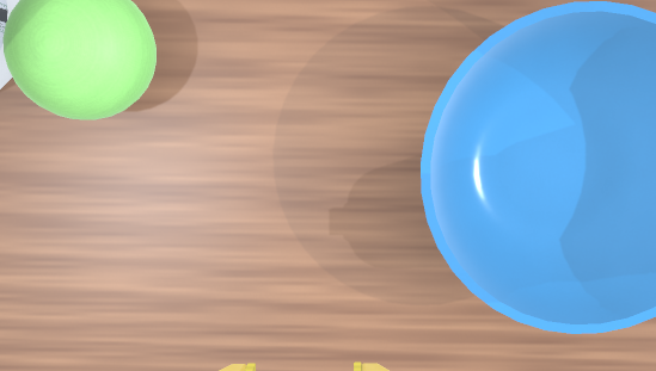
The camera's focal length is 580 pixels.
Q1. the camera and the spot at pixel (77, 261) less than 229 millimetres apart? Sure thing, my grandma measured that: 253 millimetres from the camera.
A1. no

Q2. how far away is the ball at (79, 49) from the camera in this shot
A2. 193 millimetres

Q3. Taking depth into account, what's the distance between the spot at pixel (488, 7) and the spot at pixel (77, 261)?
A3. 204 millimetres

